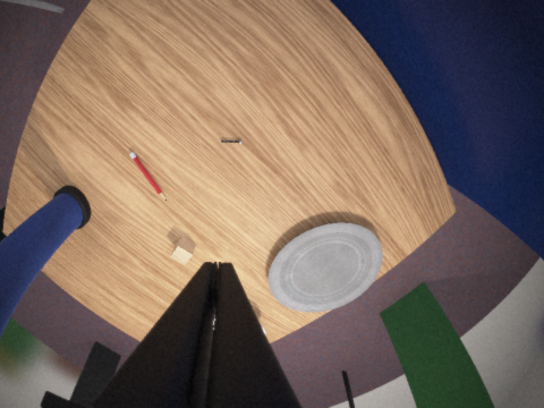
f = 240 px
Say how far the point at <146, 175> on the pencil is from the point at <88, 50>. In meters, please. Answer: ~0.237 m
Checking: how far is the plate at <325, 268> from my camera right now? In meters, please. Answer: ~0.463 m
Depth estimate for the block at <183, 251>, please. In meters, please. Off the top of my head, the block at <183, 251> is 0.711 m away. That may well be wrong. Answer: ~0.386 m
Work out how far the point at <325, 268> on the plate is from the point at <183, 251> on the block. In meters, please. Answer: ~0.274 m
